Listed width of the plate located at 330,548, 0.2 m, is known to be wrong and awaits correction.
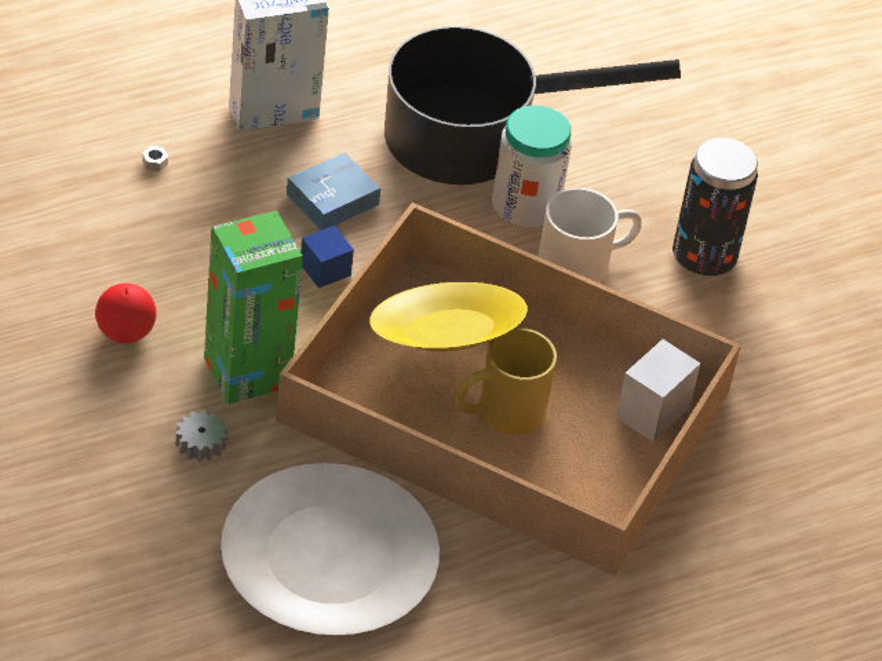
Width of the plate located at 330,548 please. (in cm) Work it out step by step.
Distance ≈ 307.8 cm
Edge pixels: (222, 548), (438, 548)
Span in pixels = 438 − 222 = 216 px
Focal length ≈ 3020 px
Real span = distance × span in pixels ÷ focal length = 307.8 × 216 ÷ 3020 = 22.0 cm
